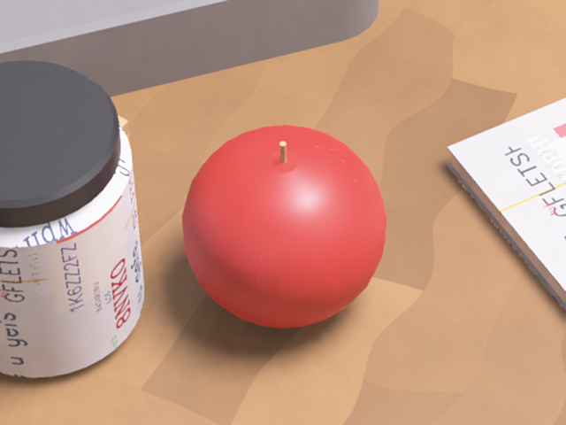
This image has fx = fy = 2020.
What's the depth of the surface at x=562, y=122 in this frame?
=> 88.5 centimeters.
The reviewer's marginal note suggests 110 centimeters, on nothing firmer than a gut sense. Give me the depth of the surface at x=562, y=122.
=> 88.5 centimeters.
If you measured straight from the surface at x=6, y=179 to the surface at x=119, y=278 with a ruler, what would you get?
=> 7.2 centimeters.
